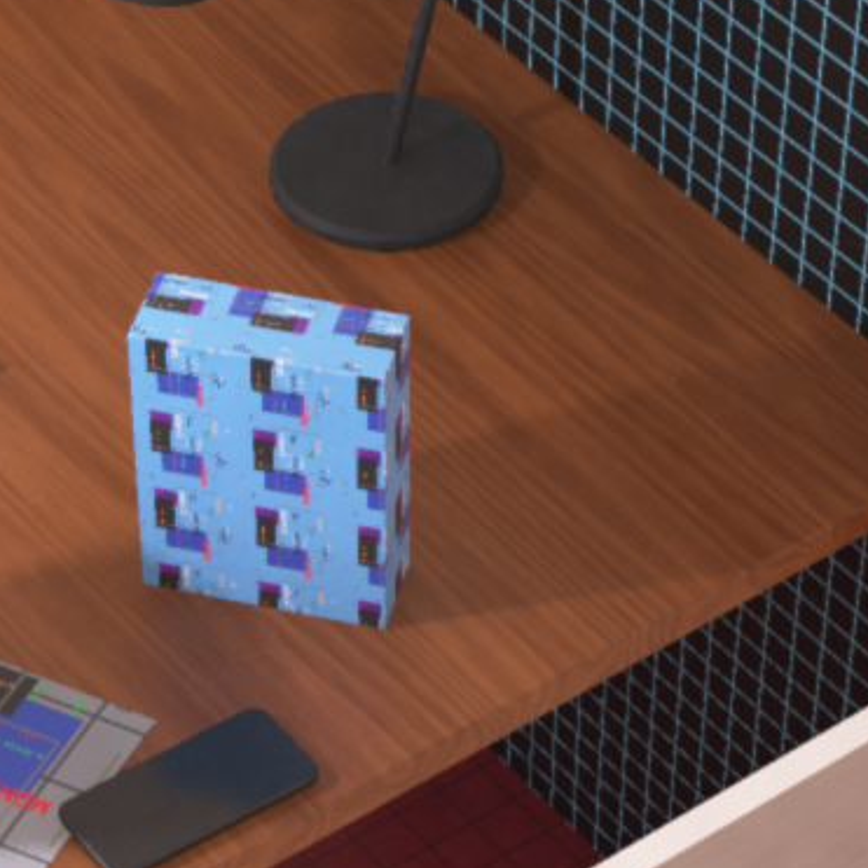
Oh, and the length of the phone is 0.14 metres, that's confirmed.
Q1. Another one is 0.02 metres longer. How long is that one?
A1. 0.16 metres

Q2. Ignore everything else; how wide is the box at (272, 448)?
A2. 0.16 metres

